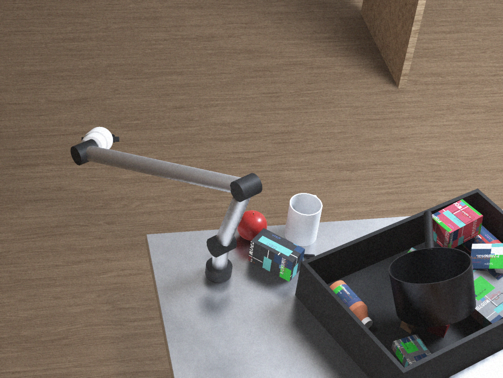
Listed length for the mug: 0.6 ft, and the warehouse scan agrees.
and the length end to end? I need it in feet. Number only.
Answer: 0.6
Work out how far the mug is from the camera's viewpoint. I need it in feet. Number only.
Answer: 12.2
